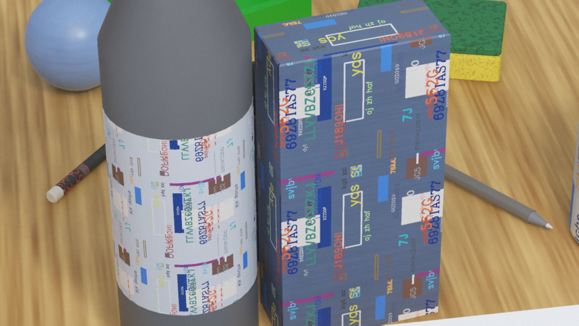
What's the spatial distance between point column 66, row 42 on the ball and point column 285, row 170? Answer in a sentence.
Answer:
My estimate is 28.9 cm.
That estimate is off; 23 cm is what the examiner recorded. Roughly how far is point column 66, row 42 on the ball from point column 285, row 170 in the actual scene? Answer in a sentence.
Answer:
You said it's 23 cm.
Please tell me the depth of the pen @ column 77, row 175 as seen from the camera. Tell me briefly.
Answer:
88.2 cm from the camera.
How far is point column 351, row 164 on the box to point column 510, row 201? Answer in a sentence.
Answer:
It comes to 14.4 cm.
